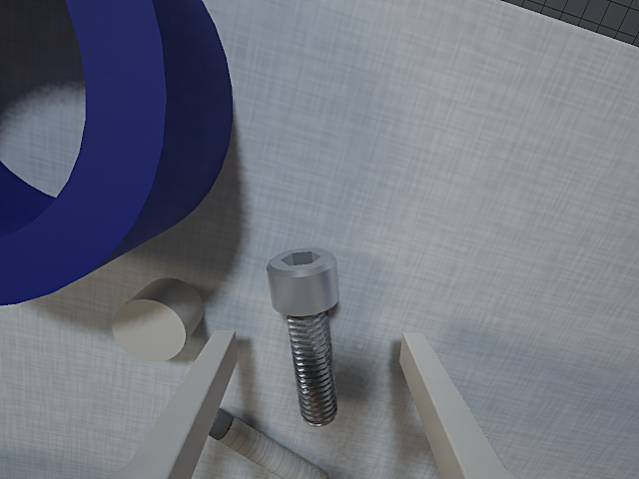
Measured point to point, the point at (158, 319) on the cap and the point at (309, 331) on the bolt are 2.1 inches apart.
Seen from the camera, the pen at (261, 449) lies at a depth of 5.4 inches.
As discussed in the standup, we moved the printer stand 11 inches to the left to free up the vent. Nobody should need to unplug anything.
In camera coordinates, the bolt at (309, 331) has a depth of 4.2 inches.
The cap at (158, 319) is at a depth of 4.2 inches.
